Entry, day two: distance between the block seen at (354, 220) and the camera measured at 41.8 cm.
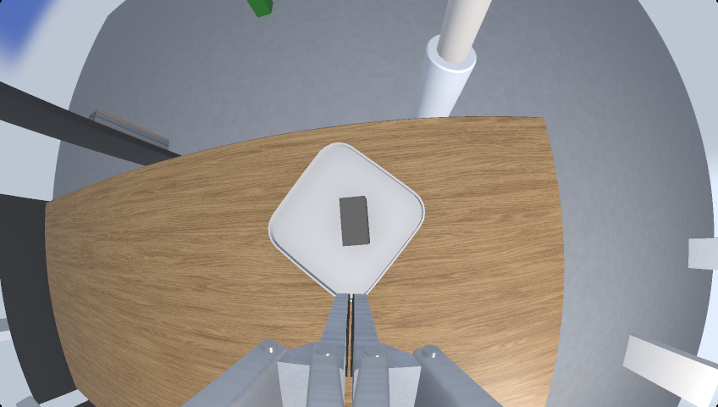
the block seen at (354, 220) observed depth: 41.8 cm
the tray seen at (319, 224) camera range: 47.1 cm
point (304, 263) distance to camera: 46.7 cm
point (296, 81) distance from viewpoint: 180 cm
